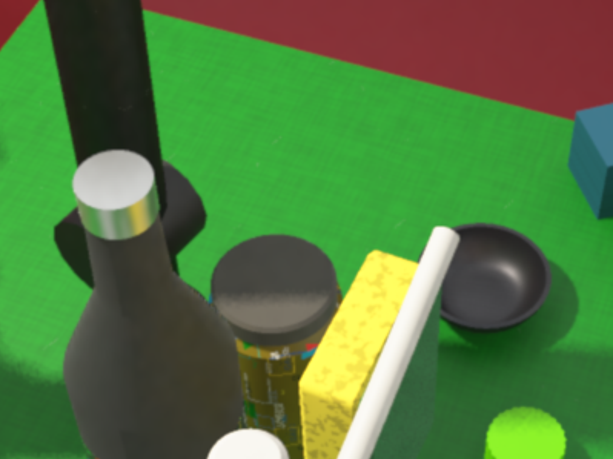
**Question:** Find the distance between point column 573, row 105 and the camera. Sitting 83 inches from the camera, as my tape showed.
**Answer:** 83 inches

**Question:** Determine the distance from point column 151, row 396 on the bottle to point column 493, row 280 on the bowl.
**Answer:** 13.3 inches

